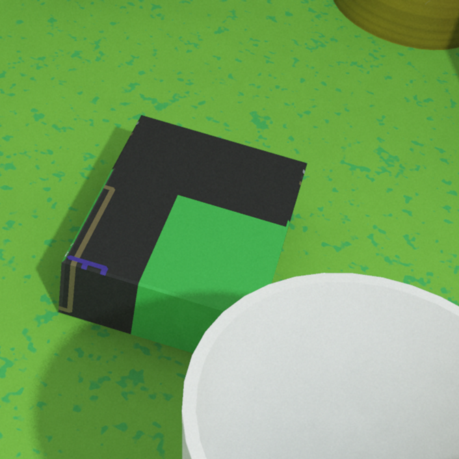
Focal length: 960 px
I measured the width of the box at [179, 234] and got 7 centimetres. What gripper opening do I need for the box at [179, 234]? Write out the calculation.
Actual span ≈ 7.0 cm (your figure)
No estimate is needed, so the answer is 7.0 cm.
